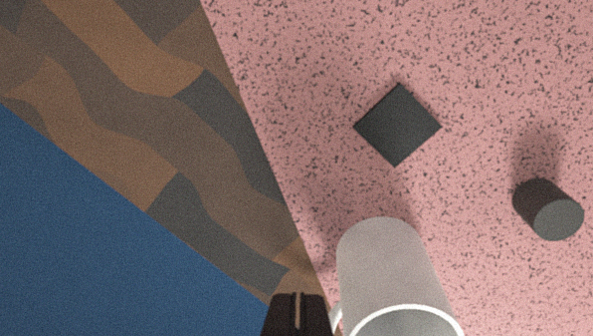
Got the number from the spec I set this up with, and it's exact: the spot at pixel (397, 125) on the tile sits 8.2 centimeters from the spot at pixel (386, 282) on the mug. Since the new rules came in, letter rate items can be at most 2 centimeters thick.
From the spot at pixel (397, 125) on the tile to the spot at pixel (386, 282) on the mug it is 8.2 centimeters.
